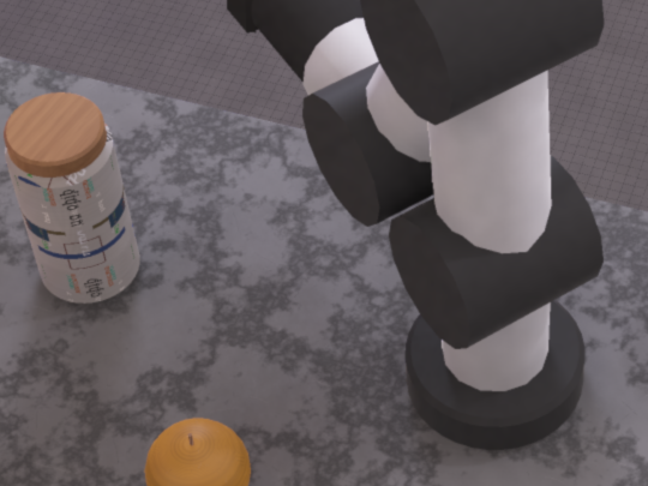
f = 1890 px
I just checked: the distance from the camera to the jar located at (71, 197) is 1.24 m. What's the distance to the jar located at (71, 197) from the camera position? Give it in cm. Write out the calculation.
Depth ≈ 124.0 cm (your figure)
So the depth is 124.0 cm.
